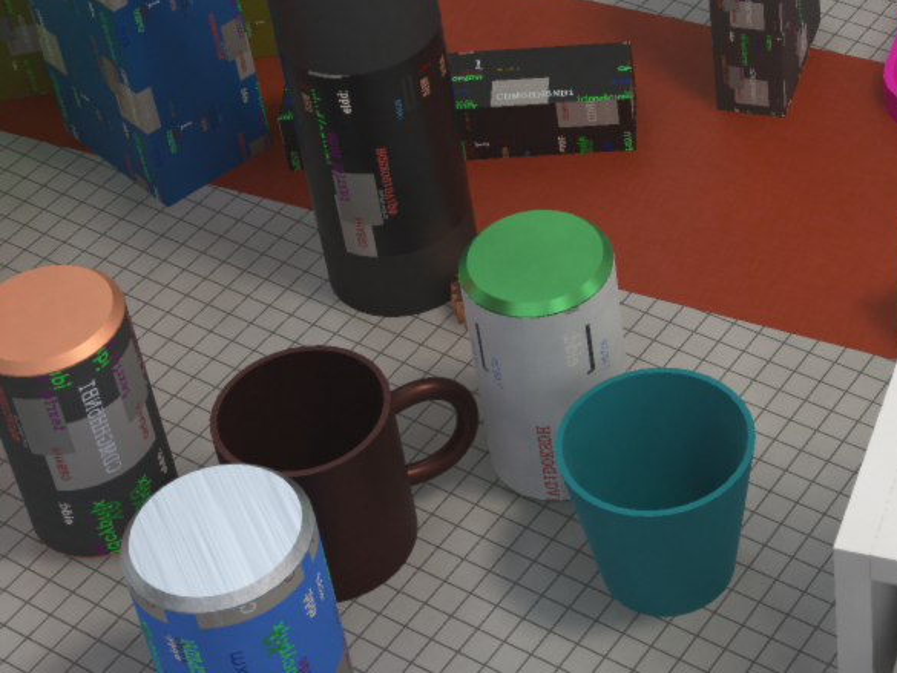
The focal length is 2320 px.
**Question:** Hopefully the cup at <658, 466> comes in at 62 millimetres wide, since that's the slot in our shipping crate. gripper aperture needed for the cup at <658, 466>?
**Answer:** roughly 77 millimetres

